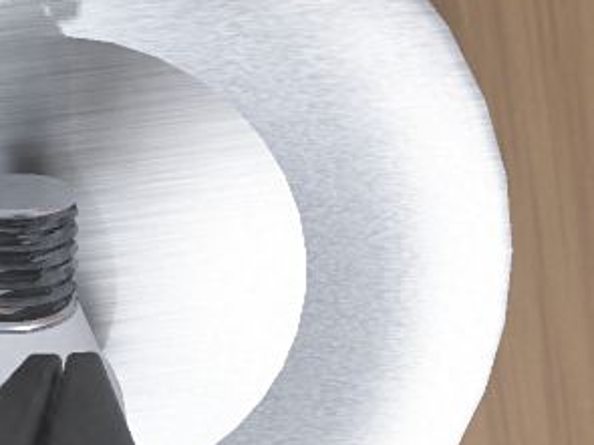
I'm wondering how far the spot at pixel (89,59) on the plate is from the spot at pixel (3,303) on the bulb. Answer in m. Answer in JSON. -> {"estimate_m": 0.058}
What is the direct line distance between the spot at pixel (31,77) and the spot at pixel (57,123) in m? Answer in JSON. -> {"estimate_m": 0.012}
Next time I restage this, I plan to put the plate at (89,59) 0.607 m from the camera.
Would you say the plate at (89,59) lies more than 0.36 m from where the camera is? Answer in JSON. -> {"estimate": false}
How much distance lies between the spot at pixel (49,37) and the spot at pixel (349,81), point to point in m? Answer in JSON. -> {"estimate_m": 0.068}
